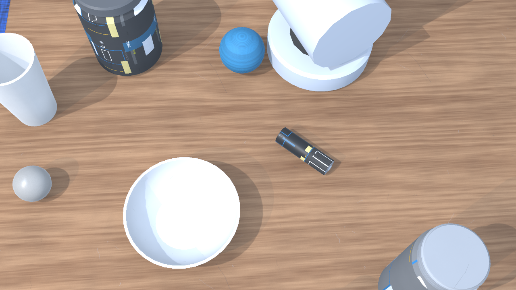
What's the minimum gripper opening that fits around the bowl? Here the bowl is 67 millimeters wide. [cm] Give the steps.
Actual size ≈ 6.7 cm (given)
So the width is 6.7 cm.
